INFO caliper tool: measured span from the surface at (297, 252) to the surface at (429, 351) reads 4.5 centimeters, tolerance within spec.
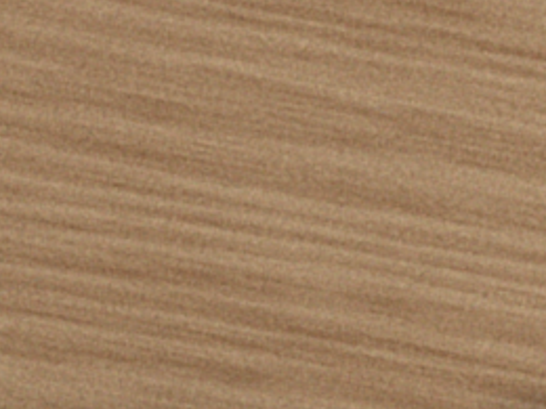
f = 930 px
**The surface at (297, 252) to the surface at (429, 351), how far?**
4.5 centimeters

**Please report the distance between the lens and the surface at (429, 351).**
25.7 centimeters

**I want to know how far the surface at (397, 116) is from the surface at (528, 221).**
4.5 centimeters

